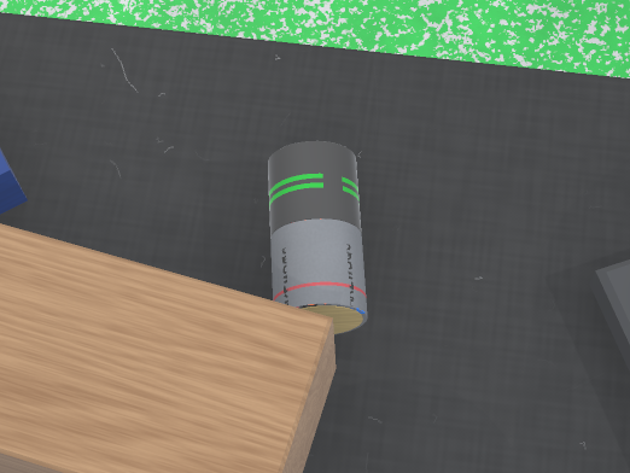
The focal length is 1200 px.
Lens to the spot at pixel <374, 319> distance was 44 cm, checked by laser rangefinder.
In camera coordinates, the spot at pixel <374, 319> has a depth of 44 cm.
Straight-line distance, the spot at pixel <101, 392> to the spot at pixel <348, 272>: 10 cm.
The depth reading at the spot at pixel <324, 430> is 42 cm.
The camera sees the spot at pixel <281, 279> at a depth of 42 cm.
